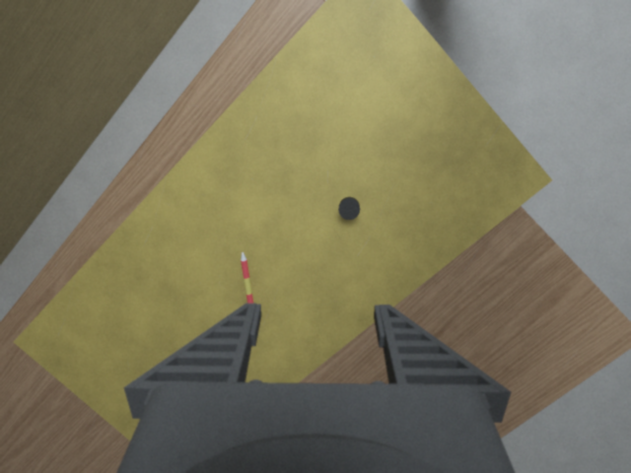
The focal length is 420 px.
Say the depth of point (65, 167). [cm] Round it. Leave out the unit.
113
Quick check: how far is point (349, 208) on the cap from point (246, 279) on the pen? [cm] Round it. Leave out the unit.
15
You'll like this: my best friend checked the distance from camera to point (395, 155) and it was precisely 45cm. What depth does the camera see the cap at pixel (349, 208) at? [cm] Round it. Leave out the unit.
46
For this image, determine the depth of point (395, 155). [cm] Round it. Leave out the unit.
45
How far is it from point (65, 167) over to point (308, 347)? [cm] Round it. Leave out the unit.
95
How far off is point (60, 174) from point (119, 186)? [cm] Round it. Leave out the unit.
81
